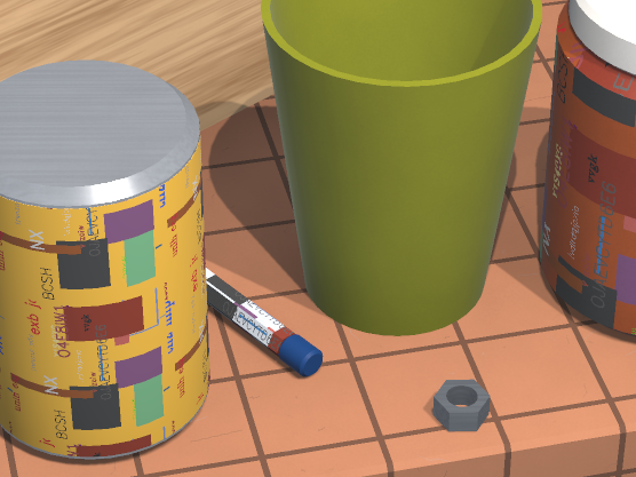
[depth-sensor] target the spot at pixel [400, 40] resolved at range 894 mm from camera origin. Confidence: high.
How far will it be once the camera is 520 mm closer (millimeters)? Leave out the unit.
374
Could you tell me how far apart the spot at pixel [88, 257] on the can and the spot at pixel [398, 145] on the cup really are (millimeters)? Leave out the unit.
122
